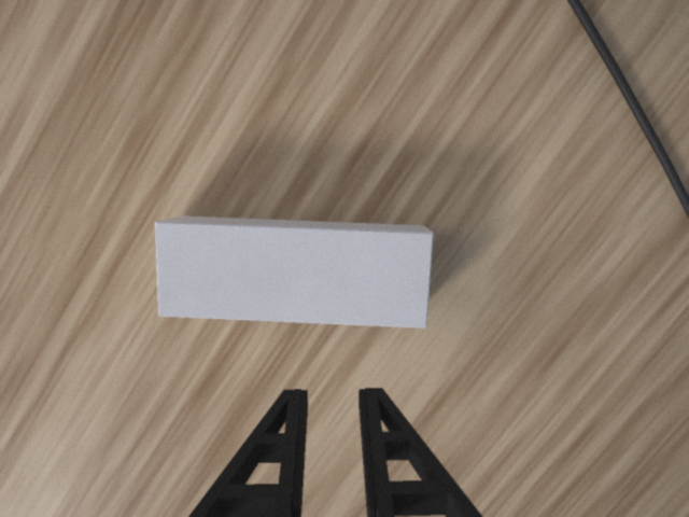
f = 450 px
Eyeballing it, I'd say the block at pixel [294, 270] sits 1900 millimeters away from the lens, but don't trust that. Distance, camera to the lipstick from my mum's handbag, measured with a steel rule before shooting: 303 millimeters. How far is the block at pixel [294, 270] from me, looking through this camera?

It's roughly 176 millimeters from the lens.

